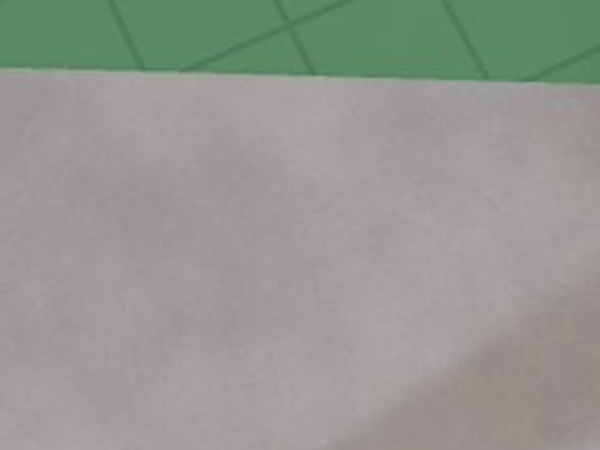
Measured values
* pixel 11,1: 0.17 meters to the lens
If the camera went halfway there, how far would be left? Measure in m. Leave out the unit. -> 0.085
